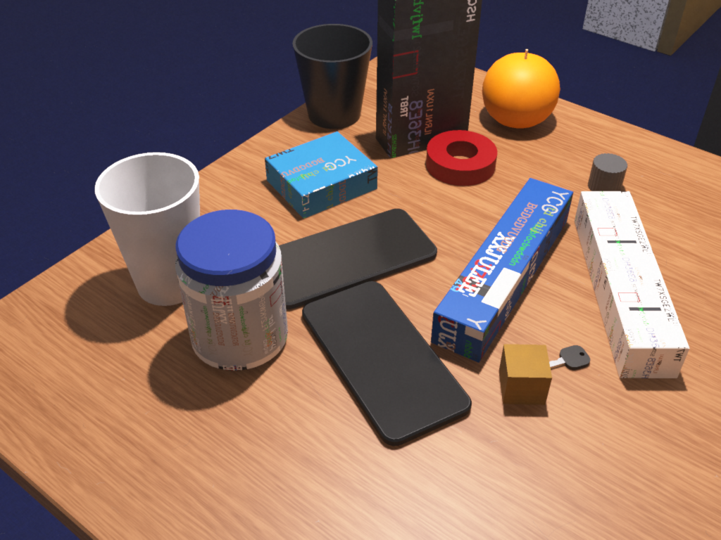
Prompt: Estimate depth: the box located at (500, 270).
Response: That's 26.3in.

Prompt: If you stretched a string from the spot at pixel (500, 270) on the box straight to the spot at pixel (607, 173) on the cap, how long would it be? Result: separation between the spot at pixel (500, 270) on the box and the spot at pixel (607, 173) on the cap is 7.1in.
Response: I get 7.1in.

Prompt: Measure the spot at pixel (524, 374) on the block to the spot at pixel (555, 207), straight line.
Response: It comes to 7.3in.

